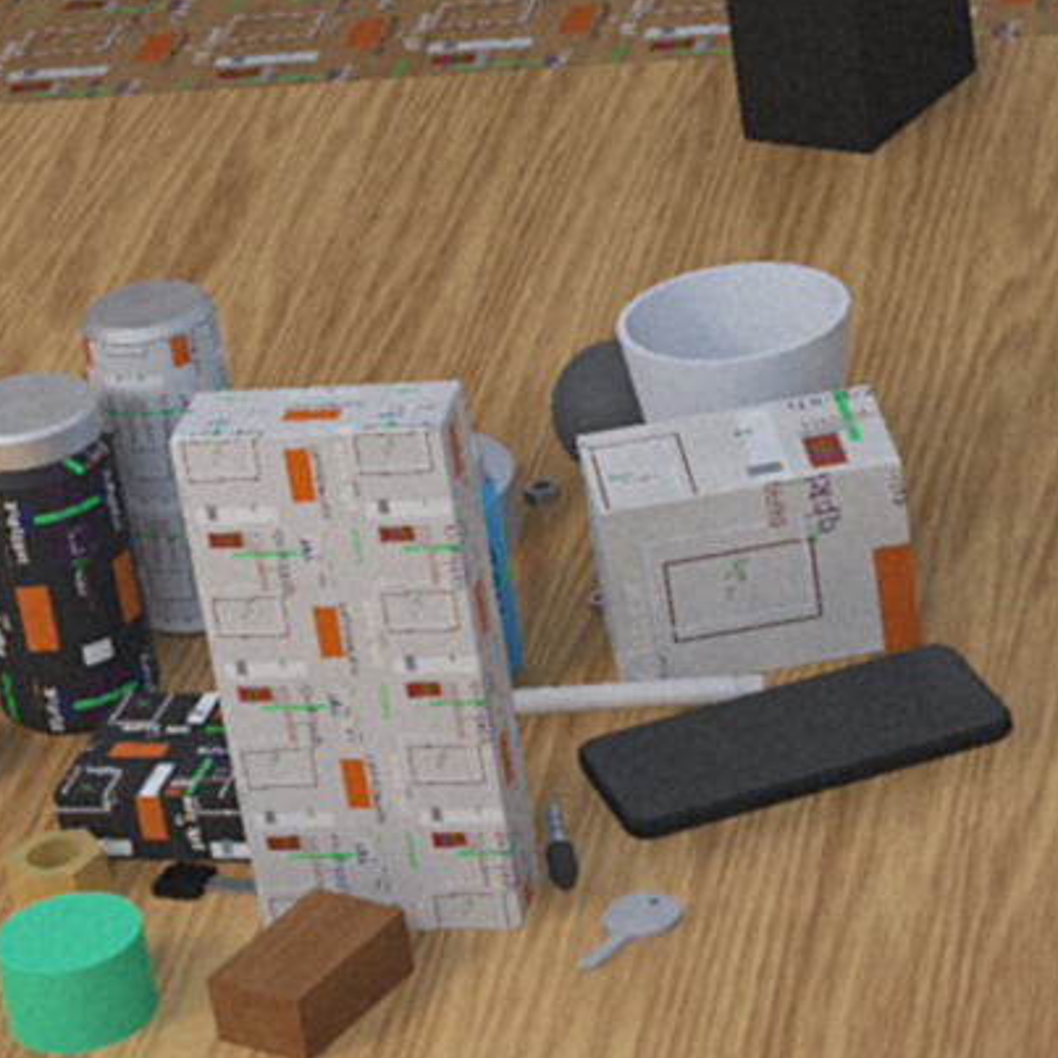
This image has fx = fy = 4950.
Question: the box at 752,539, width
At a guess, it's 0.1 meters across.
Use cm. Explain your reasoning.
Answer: Distance from the camera ~ 182.7 cm
Endpoints: (598, 567), (903, 513)
Span in pixels = sqrt((903 - 598)**2 + (567 - 513)**2) = 310 px
Physical span = distance from the camera * span in pixels / focal length = 182.7 * 310 / 4950 = 11.4 cm
